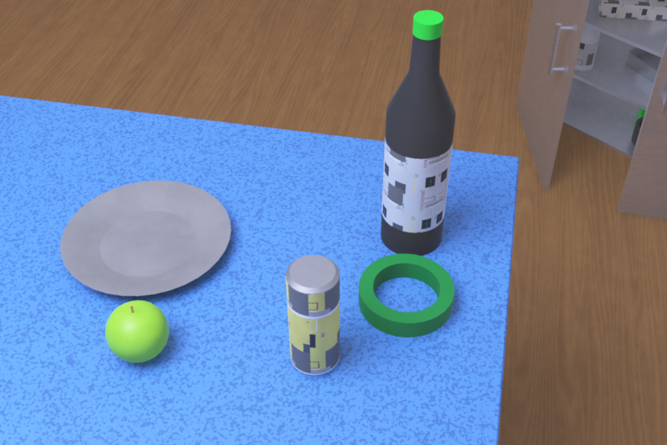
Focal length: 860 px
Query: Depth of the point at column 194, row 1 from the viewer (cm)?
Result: Around 279.9 cm
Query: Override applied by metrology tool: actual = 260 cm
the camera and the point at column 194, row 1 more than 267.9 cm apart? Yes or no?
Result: No
